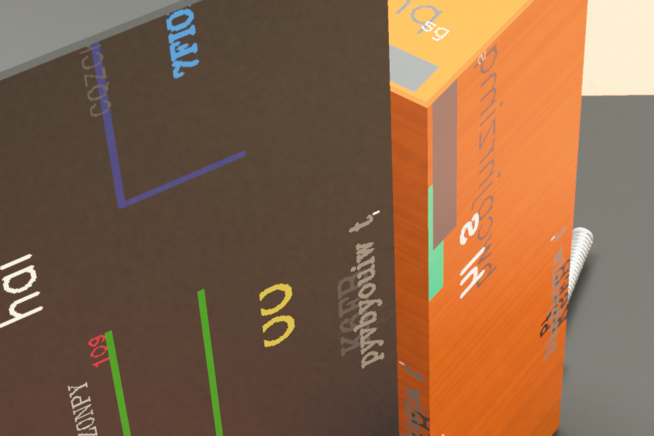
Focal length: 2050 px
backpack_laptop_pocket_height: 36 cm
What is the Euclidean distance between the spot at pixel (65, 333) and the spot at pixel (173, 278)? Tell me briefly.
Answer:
Around 2 cm, point to point.
